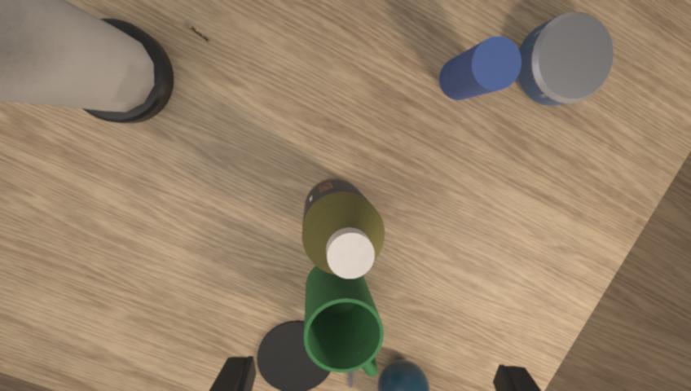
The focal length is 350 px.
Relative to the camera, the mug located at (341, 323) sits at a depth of 36.3 cm.
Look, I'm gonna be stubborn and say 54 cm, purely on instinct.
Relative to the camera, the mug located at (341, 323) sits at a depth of 36.3 cm.
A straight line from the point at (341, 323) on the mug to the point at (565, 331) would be 28.1 cm long.
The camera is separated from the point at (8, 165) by 33.1 cm.
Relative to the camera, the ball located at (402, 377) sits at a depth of 36.2 cm.
